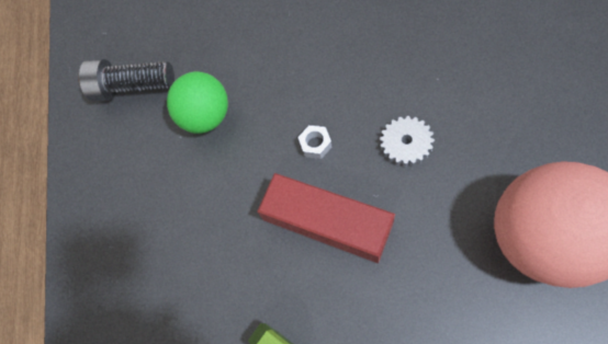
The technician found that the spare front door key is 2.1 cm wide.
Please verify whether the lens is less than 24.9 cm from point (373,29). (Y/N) N
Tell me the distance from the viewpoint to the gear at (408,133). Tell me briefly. It's about 33.7 cm away.
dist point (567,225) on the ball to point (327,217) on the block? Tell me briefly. The distance is about 12.5 cm.
